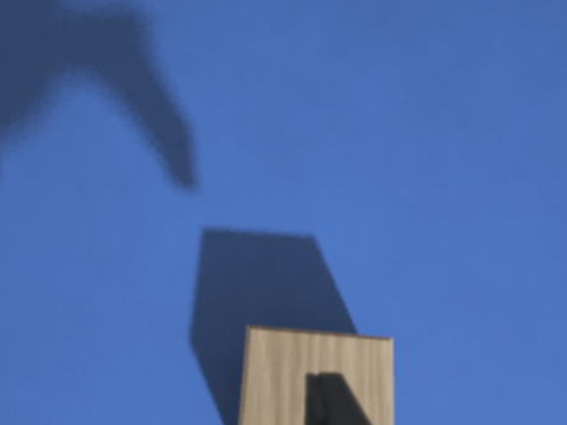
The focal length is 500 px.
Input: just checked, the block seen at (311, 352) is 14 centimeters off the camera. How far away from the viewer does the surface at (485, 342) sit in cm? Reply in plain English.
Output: The range from the camera to the surface at (485, 342) is 18.4 centimeters.
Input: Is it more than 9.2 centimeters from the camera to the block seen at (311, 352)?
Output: Yes.
